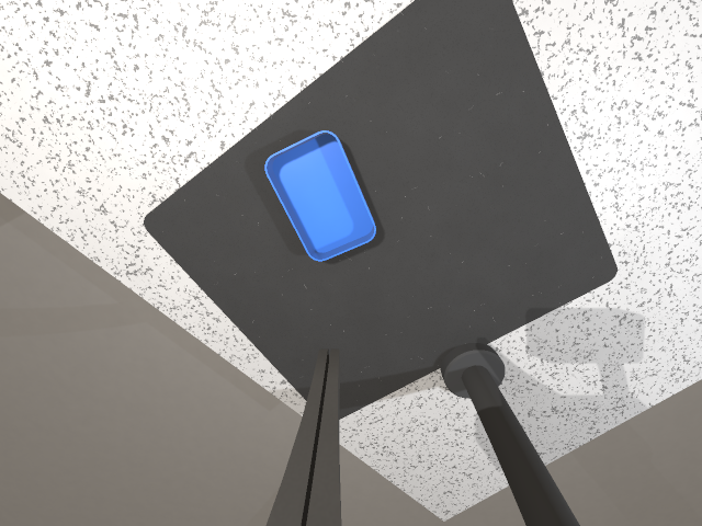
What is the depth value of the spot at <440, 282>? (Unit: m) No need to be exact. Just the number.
0.41
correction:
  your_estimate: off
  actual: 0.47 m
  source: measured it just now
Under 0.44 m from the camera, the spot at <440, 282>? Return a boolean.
False
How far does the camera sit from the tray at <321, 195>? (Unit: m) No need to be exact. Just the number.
0.42
